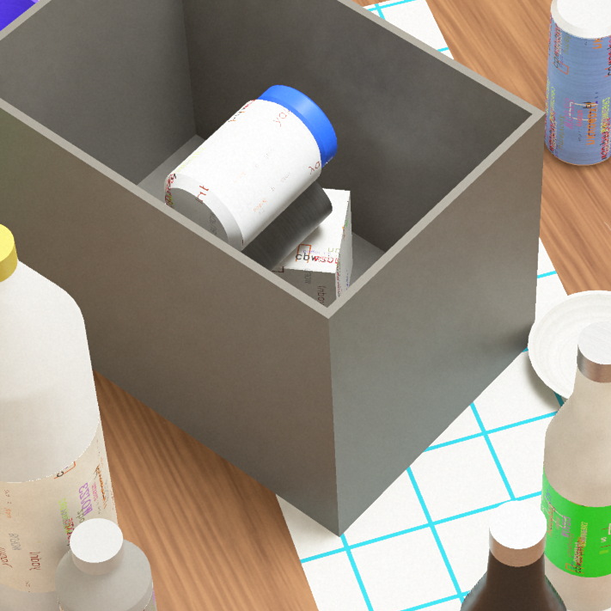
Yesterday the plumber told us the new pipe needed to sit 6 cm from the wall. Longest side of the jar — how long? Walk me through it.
Depth ≈ 156.9 cm
Opposite edges: (195, 222), (316, 106)
Apparent span = √((316 − 195)² + (222 − 106)²) = 168 px
Focal length ≈ 2620 px
True span = depth × apparent span ÷ focal length = 156.9 × 168 ÷ 2620 = 10.1 cm
